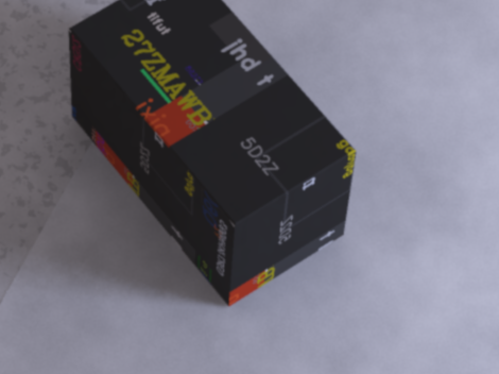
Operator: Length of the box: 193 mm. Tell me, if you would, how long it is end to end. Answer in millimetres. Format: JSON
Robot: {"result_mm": 193}
